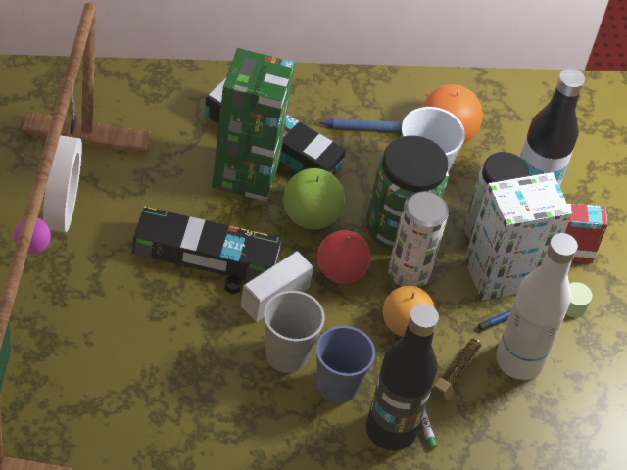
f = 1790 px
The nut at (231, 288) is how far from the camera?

The camera is 2.15m from the nut at (231, 288).

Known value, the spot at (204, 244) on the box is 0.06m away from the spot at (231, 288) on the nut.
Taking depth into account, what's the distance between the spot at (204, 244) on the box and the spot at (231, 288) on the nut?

I get 0.06m.

